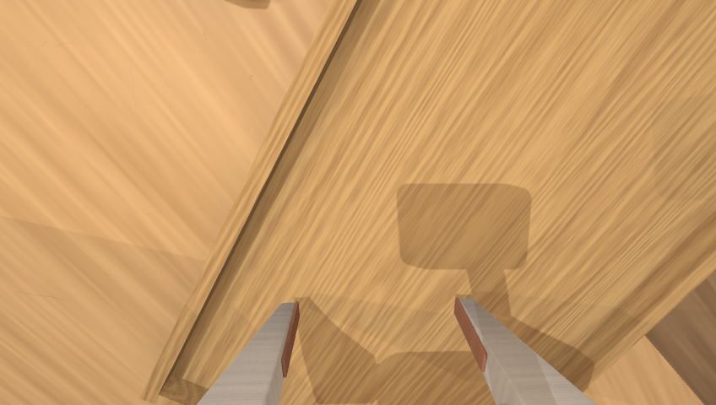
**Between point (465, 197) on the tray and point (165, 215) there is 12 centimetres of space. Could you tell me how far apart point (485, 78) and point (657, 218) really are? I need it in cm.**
9.1

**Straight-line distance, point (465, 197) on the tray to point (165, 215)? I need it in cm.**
12

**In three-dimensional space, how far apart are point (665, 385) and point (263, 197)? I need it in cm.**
21.5

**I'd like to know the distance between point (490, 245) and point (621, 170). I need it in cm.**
5.5

